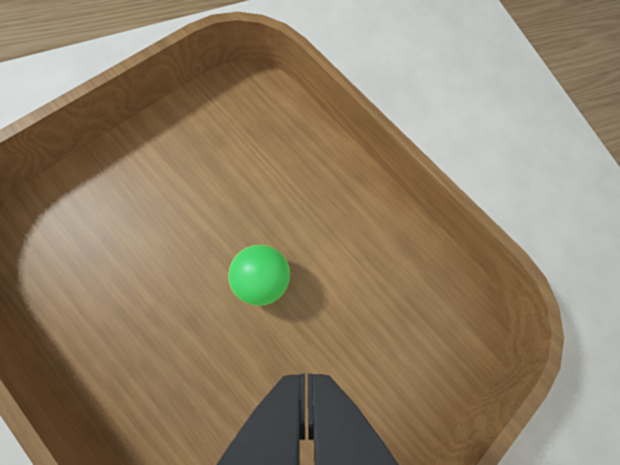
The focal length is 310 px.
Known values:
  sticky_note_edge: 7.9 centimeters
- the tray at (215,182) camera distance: 22.2 centimeters
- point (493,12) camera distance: 29.6 centimeters
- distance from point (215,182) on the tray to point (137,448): 16.6 centimeters
